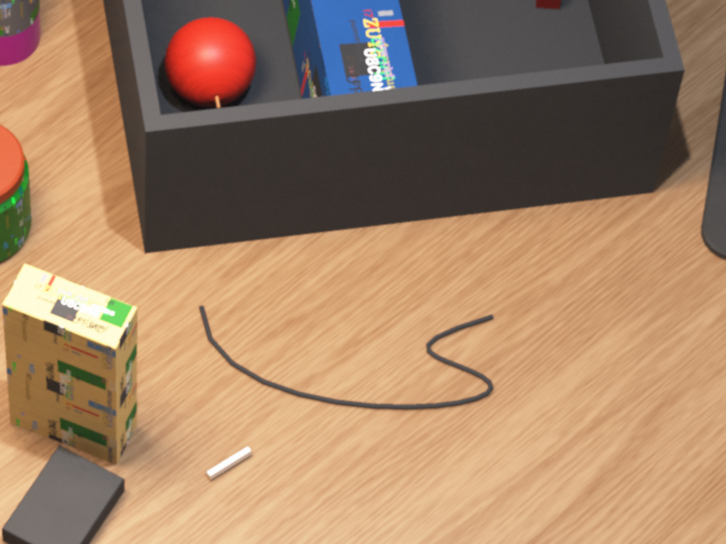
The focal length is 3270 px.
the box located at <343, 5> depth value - 251 cm.
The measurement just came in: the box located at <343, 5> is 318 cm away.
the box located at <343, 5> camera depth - 318 cm.
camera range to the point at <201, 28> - 319 cm.
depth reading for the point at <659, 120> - 312 cm.
